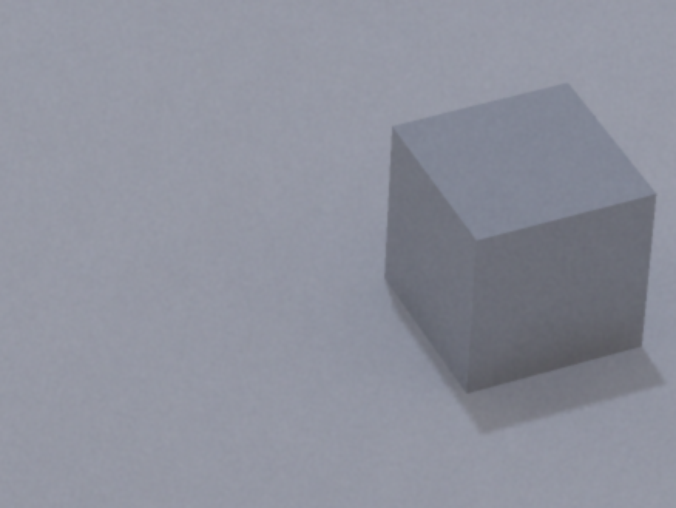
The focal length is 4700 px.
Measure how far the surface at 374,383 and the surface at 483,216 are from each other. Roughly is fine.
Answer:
about 0.05 m
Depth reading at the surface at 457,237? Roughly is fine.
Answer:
about 1.12 m
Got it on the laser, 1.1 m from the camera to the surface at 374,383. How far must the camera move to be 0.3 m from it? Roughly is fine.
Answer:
0.8 m
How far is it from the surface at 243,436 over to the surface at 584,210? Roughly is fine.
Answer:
about 0.09 m
